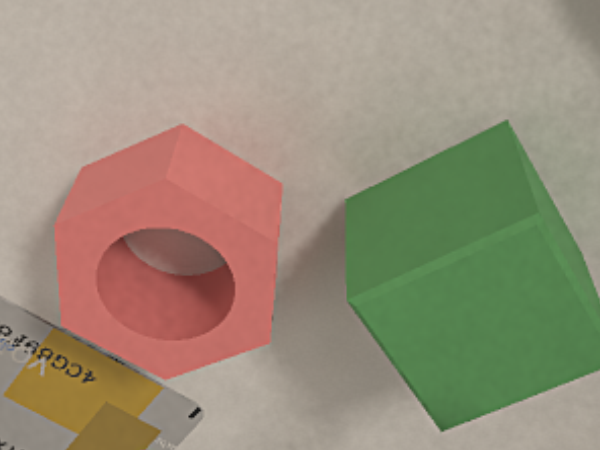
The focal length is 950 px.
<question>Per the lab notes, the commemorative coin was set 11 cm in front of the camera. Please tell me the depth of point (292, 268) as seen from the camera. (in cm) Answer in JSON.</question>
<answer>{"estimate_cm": 19.1}</answer>
